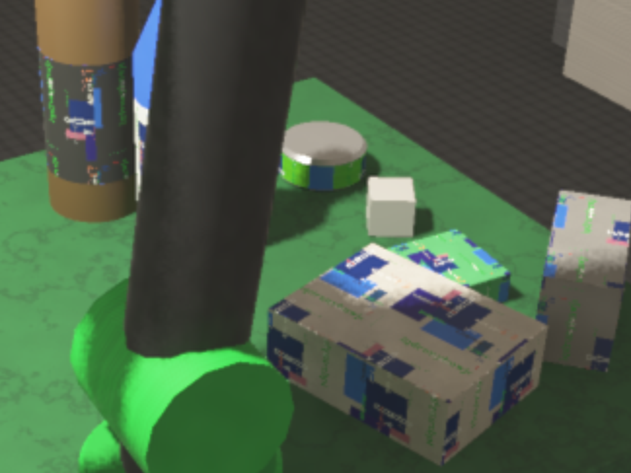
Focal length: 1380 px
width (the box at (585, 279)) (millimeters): 58
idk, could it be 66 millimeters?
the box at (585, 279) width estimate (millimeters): 58
